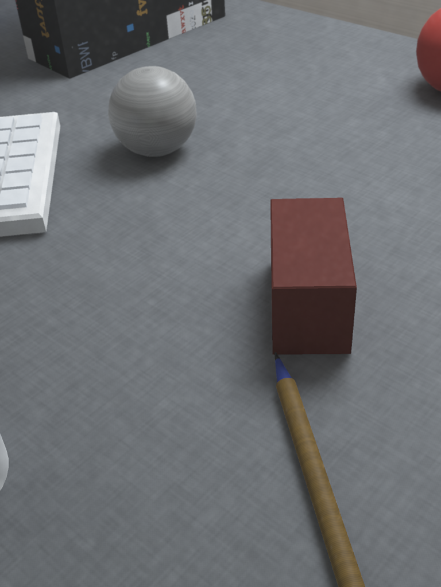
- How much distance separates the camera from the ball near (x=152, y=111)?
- The depth is 18 inches.
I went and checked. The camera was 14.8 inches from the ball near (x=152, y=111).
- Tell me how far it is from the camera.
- 14.8 inches from the camera.
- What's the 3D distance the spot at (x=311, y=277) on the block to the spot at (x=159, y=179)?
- It comes to 5.8 inches.
